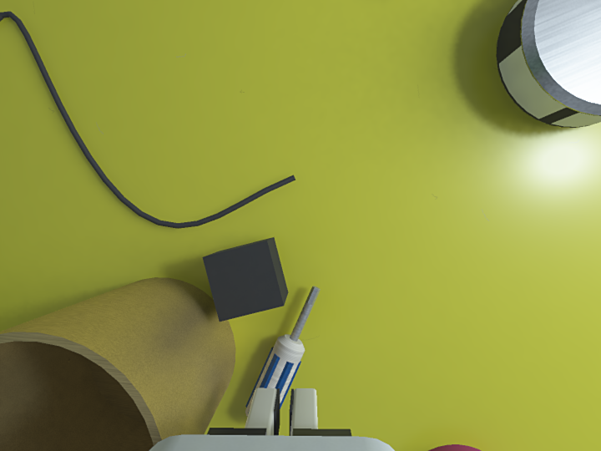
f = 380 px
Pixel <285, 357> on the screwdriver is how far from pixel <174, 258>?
0.088 m
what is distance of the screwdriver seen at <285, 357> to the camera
0.212 m
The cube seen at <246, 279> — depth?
0.195 m
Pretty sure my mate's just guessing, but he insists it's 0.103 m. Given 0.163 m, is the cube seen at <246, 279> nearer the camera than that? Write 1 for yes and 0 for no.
0
